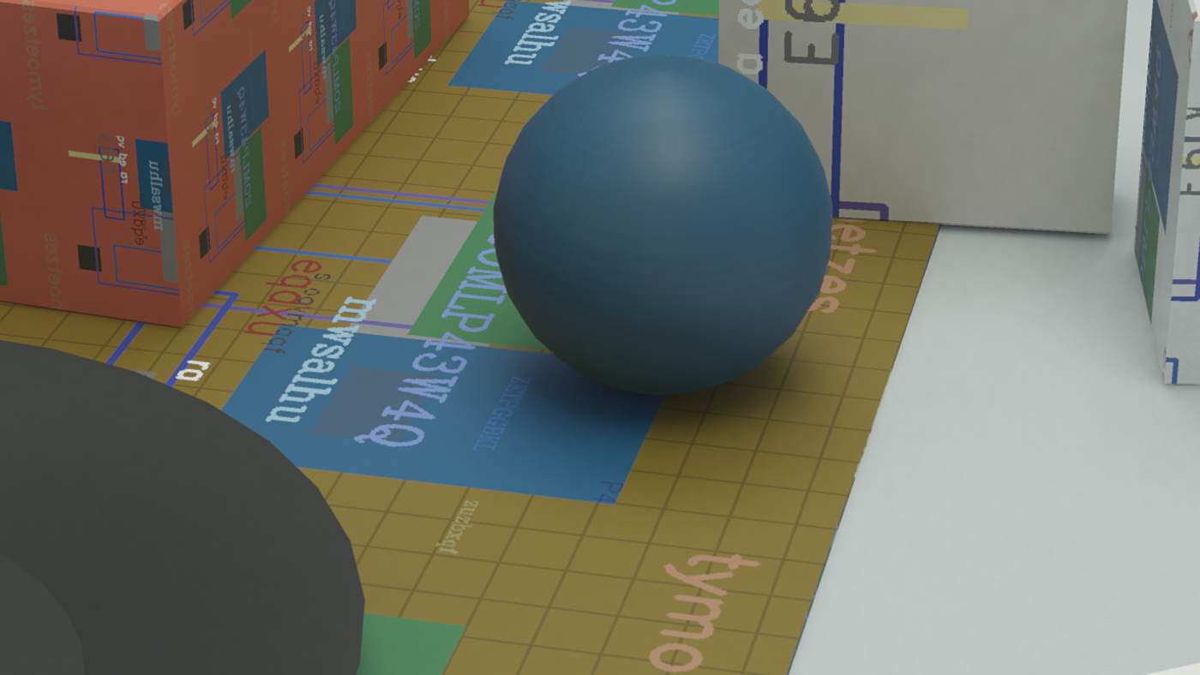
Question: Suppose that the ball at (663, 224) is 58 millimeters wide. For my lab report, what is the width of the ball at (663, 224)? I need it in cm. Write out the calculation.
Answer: Actual size ≈ 5.8 cm (from the question)
No estimate is needed, so the answer is 5.8 cm.
